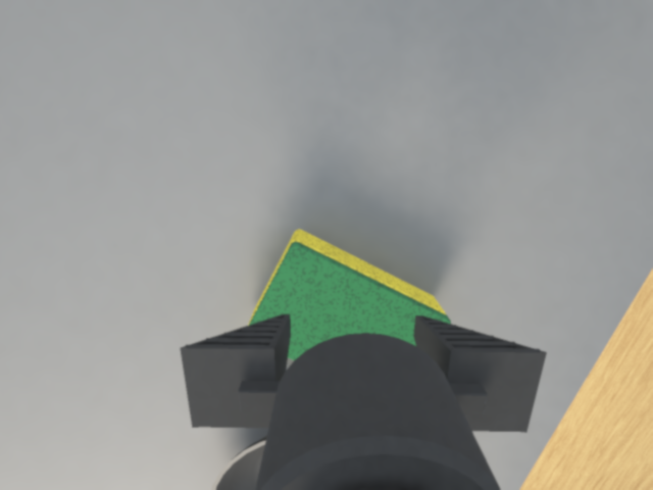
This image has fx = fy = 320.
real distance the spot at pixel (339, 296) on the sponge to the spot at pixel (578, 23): 19.6 cm.
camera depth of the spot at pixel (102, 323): 22.7 cm.
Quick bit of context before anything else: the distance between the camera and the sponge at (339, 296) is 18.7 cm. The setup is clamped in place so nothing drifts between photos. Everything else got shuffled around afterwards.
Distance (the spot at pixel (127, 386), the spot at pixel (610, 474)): 208.2 cm.
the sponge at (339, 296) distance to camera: 18.7 cm.
